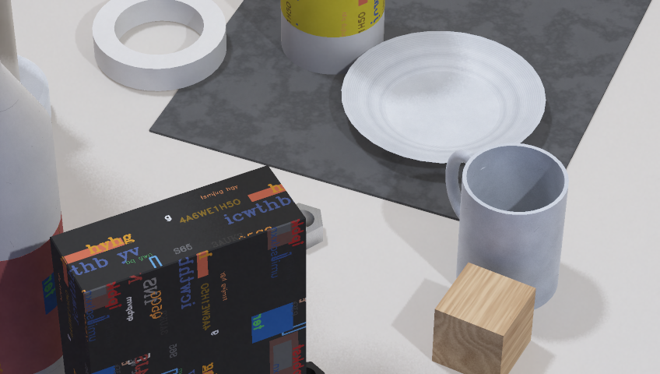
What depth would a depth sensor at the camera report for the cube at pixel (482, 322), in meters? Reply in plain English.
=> The camera sees the cube at pixel (482, 322) at a depth of 1.6 meters.
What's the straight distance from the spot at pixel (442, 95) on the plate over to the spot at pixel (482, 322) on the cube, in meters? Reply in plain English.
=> The Euclidean distance from the spot at pixel (442, 95) on the plate to the spot at pixel (482, 322) on the cube measures 0.3 meters.
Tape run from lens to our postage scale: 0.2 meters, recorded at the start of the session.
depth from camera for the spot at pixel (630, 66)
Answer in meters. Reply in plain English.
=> The camera is separated from the spot at pixel (630, 66) by 1.9 meters.
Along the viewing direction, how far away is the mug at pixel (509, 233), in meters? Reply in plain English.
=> The mug at pixel (509, 233) sits 1.6 meters from the camera.
